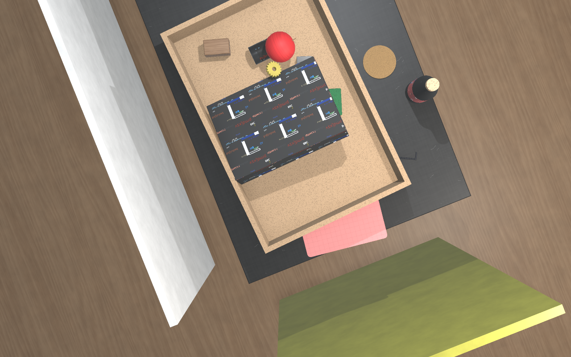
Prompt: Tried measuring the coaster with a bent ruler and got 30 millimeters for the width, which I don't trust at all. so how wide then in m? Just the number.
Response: 0.08

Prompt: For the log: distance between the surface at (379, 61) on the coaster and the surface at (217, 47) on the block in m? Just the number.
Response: 0.42

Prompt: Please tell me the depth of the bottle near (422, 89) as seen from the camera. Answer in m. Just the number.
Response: 1.9

